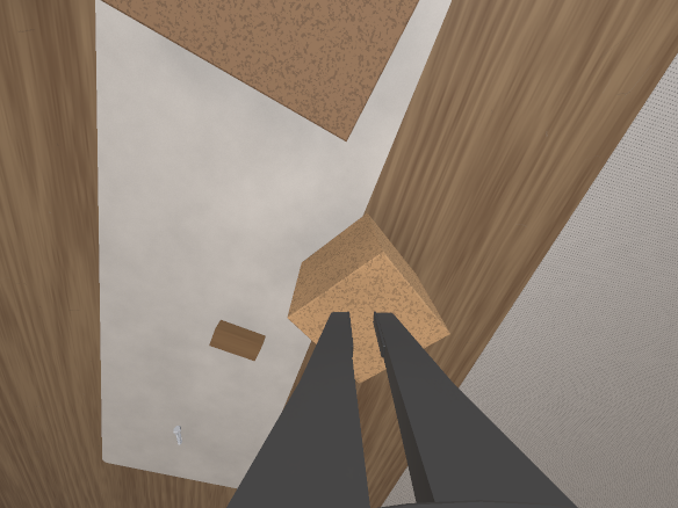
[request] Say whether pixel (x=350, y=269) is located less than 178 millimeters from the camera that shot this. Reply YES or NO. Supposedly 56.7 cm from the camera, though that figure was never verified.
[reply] YES.
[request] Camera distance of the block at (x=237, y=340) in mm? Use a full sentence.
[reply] Relative to the camera, the block at (x=237, y=340) sits at a depth of 246 millimeters.
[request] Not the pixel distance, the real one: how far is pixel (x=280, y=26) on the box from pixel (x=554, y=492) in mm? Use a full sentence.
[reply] The direct distance between pixel (x=280, y=26) on the box and pixel (x=554, y=492) works out to 184 millimeters.
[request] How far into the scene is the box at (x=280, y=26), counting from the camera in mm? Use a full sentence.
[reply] Seen from the camera, the box at (x=280, y=26) lies at a depth of 121 millimeters.
